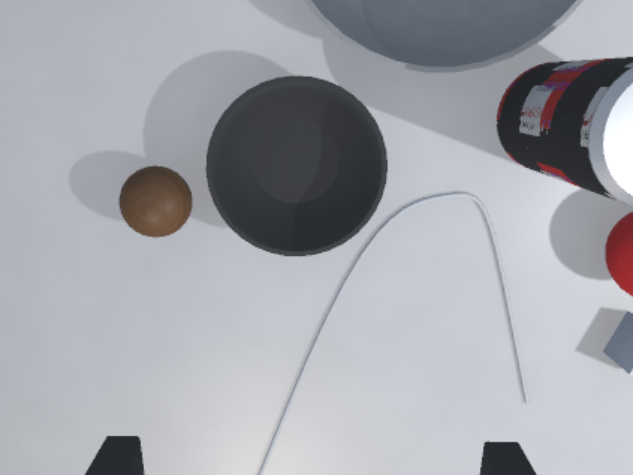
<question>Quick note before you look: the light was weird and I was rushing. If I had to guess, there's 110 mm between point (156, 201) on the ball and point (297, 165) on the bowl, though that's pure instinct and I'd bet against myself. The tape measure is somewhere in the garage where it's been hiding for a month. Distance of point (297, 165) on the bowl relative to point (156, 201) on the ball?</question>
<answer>90 mm</answer>
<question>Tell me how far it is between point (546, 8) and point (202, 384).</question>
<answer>315 mm</answer>
